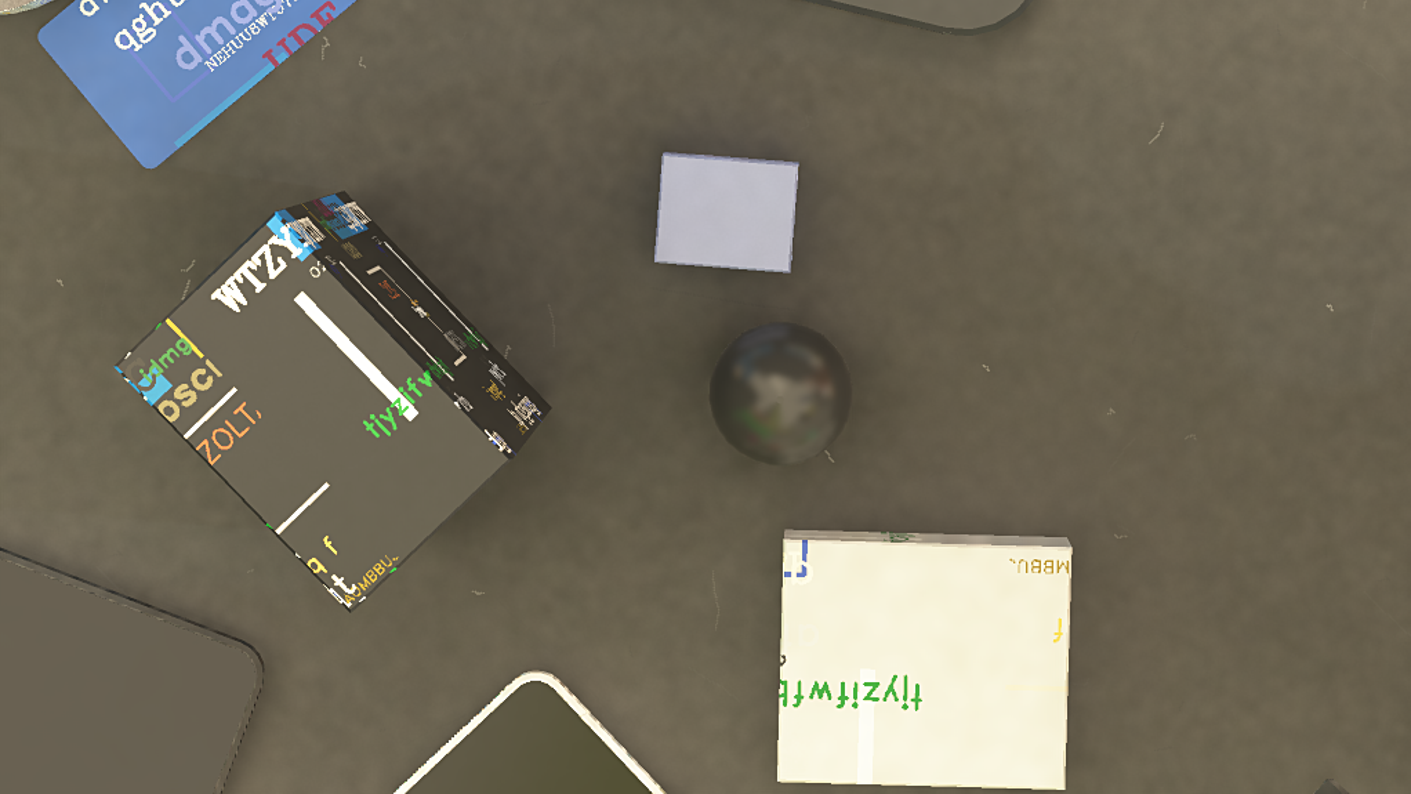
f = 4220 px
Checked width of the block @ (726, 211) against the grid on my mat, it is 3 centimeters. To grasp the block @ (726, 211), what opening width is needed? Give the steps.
Real size = 3.0 cm (as stated)
No estimate is needed, so the answer is 3.0 cm.
